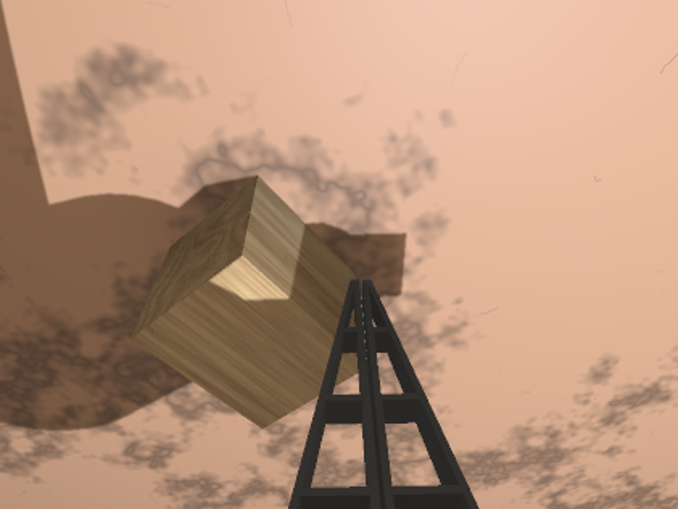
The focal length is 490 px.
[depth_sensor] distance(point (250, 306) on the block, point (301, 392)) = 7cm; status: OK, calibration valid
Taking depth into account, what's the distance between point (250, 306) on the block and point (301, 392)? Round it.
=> 7cm.
